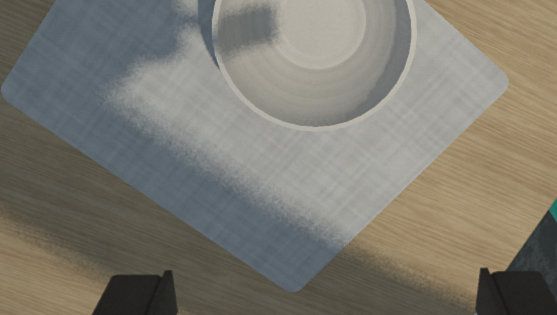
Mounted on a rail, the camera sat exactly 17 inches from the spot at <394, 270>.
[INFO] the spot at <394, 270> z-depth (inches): 17
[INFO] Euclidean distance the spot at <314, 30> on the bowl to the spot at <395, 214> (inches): 5.8
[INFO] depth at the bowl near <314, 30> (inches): 13.9
